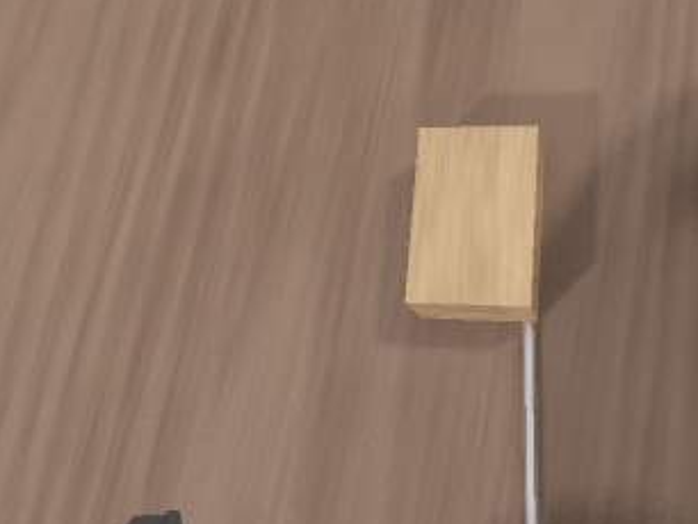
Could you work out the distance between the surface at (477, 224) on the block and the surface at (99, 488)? 11.6 centimeters.
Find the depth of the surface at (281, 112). 24.9 centimeters.
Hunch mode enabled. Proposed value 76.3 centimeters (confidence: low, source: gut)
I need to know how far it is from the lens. 24.9 centimeters.
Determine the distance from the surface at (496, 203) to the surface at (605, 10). 6.5 centimeters.
